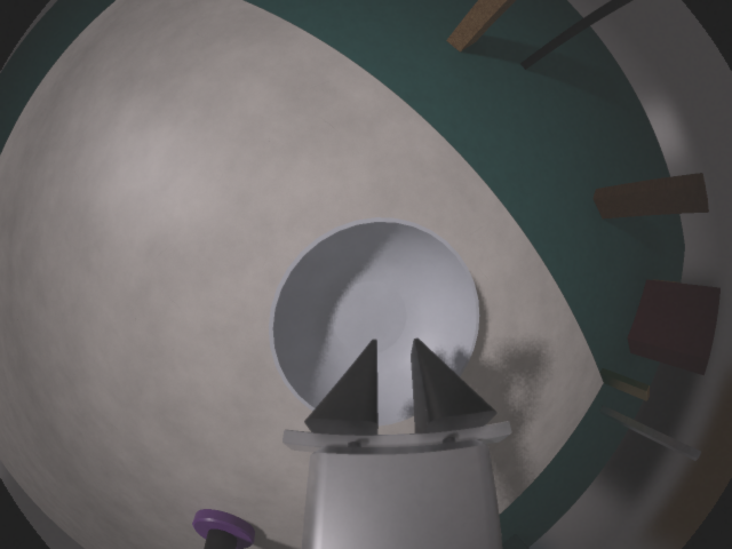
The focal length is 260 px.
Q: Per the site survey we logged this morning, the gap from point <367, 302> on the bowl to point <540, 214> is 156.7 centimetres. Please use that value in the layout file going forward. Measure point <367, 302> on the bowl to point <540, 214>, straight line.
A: It comes to 156.7 centimetres.
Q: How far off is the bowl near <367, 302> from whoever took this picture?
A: 28.2 centimetres from the camera.
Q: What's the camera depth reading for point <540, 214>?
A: It's 134 centimetres away.
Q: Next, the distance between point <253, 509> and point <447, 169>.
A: Straight line: 58.9 centimetres.
